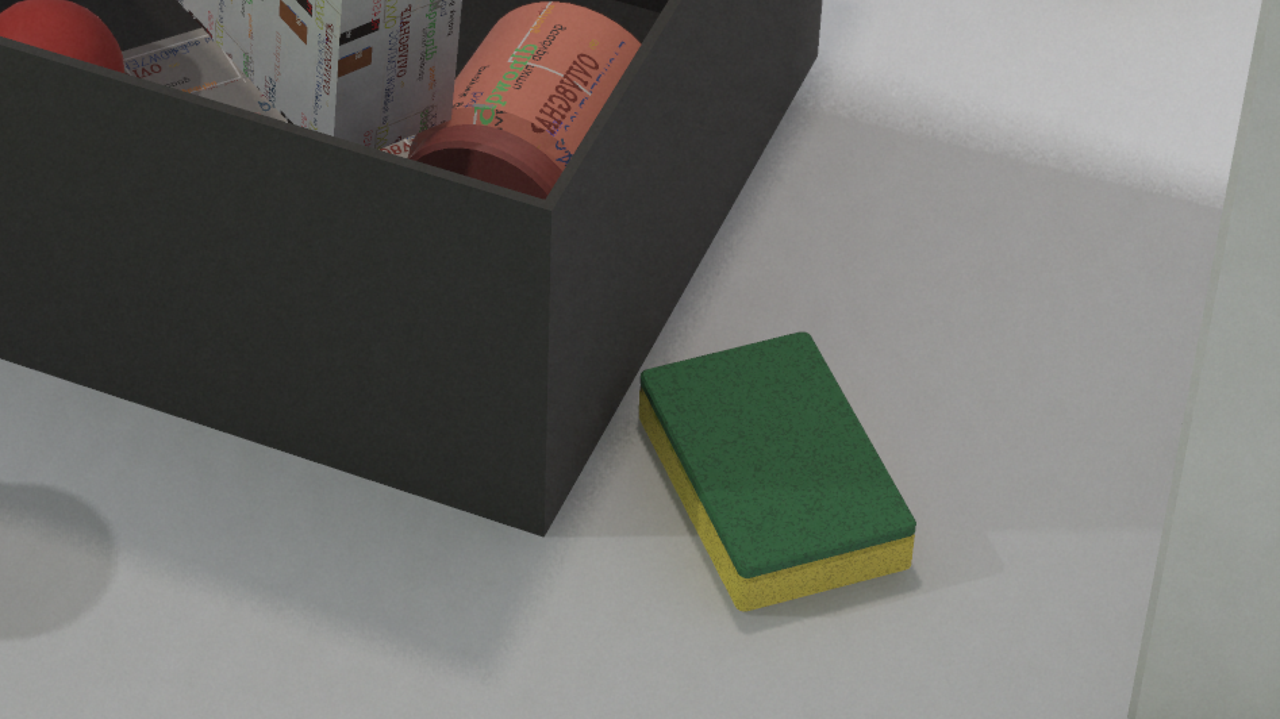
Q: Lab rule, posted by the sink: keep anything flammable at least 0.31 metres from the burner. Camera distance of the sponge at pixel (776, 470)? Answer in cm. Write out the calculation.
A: Physical span ≈ 7.5 cm
Edge pixels: (688, 514), (861, 426)
Span in the image = √((861 - 688)² + (514 - 426)²) = 194 px
Focal length ≈ 3920 px
Depth = focal length × physical span / span in the image = 3920 × 7.5 / 194 = 151.5 cm
